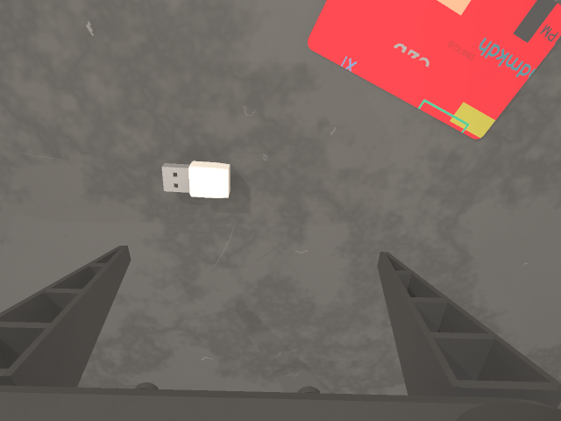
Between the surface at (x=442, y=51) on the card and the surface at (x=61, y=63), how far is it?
~14.9 cm
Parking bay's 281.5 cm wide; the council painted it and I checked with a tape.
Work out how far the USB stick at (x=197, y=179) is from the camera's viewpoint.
~16.3 cm
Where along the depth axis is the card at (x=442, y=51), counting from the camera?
~14.5 cm
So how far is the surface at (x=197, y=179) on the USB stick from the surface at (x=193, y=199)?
~1.7 cm
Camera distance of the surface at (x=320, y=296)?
~20.6 cm
